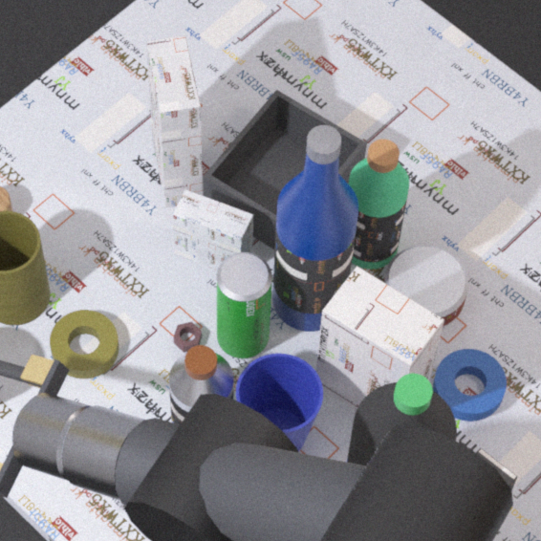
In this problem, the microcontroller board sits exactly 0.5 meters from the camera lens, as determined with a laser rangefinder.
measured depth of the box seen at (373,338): 1.6 meters
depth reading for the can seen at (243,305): 1.7 meters
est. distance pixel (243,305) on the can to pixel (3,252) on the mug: 0.3 meters
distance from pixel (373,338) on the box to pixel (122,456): 0.3 meters
